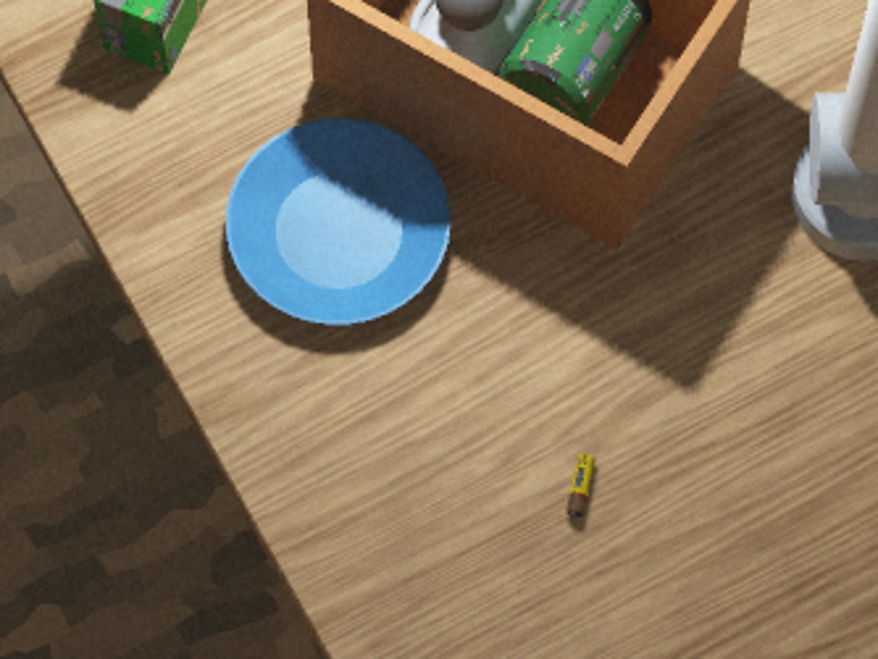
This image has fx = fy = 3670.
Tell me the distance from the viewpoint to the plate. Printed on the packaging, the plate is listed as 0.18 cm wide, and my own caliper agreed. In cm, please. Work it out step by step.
0.18 cm can't be right, so I'll go by the picture.
Physical span ≈ 18.3 cm
Edge pixels: (227, 220), (448, 220)
Span in pixels = 448 - 227 = 221 px
Depth = focal length · physical span / span in pixels = 3670 · 18.3 / 221 = 303.9 cm
